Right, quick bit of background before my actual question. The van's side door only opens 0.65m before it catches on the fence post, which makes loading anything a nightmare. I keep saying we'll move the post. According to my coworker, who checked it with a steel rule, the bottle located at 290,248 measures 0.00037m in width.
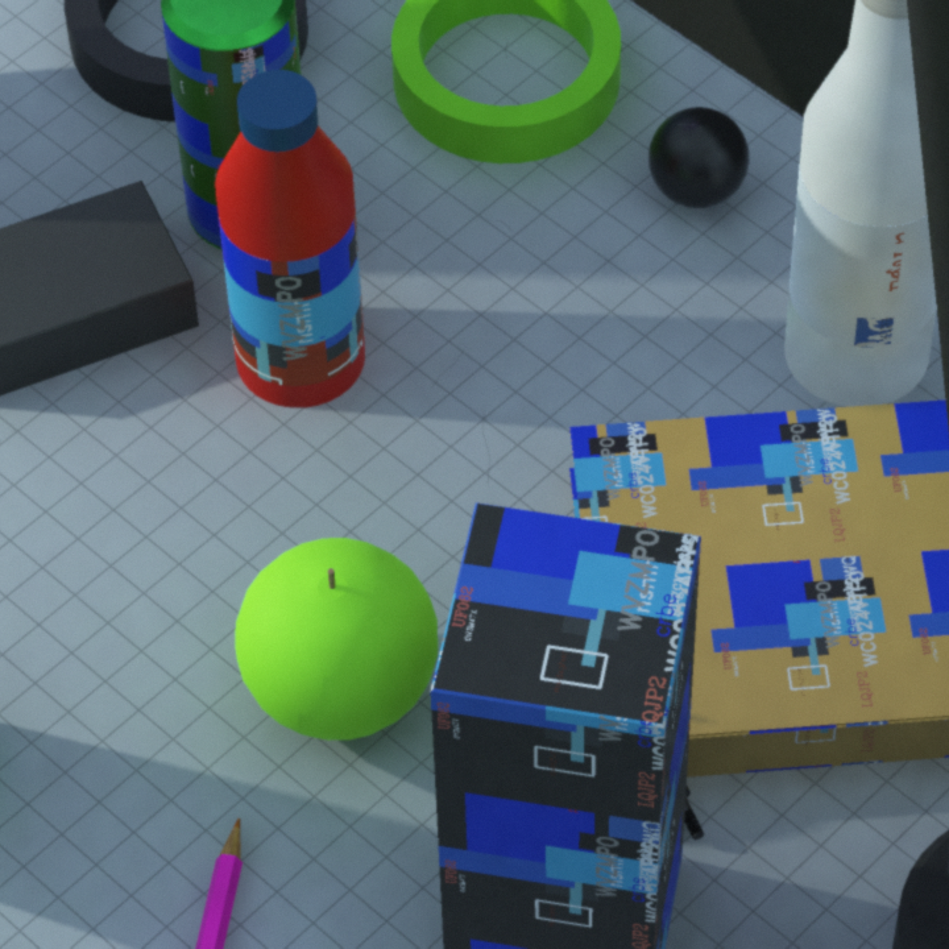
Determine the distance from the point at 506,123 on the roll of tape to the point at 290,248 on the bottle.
About 0.17m
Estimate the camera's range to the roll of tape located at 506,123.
About 1.52m
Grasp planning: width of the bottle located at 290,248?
That 0.00037m doesn't fit this picture. I'd estimate 0.05m.
